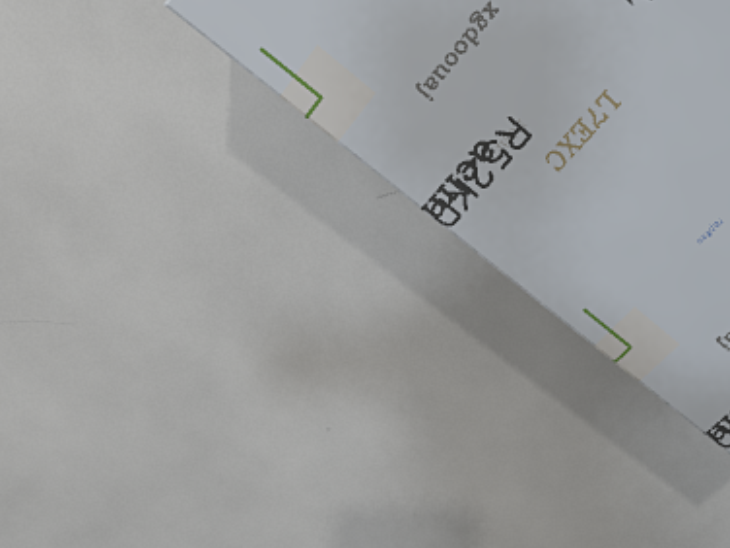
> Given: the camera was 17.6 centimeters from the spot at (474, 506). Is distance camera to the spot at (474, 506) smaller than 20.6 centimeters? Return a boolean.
true
